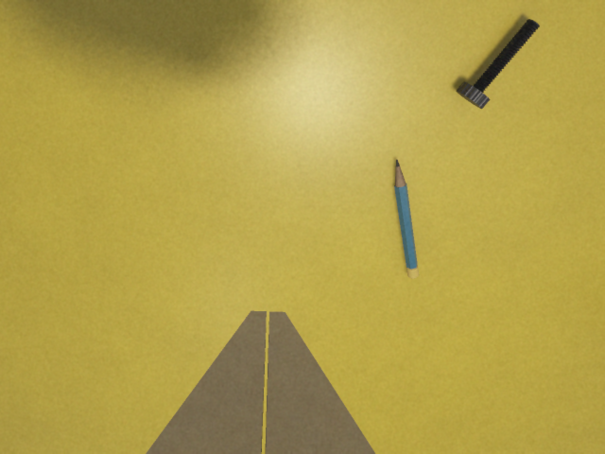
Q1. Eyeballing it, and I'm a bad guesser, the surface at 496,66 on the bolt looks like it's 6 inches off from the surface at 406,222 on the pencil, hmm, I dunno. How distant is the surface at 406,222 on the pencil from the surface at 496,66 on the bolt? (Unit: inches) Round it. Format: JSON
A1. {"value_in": 4}

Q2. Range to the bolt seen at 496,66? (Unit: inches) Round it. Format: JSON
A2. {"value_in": 9}

